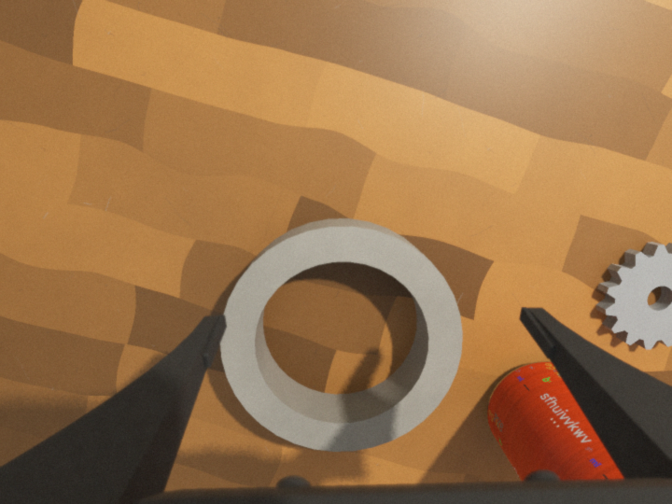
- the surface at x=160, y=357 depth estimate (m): 0.205
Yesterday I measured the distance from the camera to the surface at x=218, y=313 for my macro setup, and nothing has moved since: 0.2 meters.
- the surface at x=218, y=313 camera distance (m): 0.2
